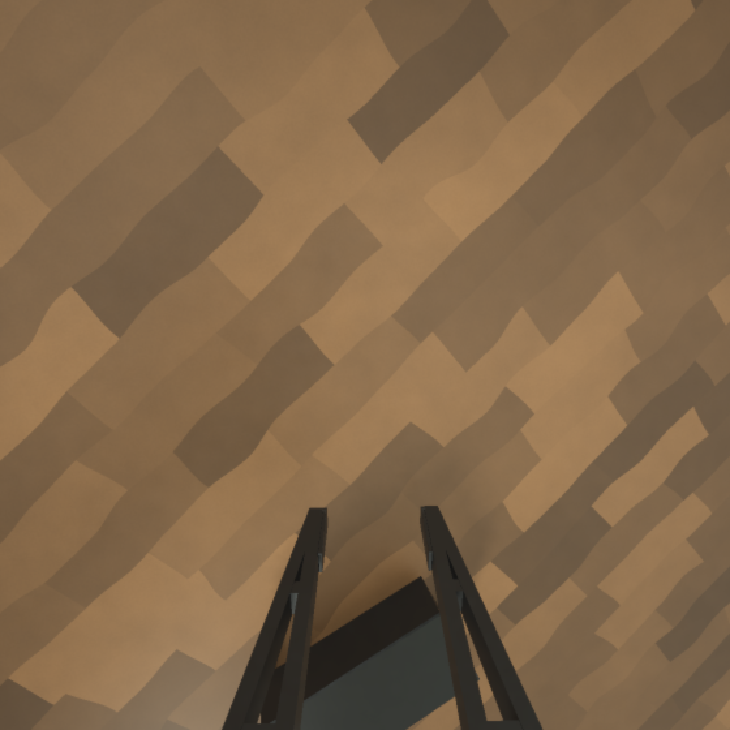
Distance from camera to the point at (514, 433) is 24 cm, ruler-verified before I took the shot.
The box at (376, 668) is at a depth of 21.6 cm.
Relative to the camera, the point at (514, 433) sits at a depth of 24 cm.
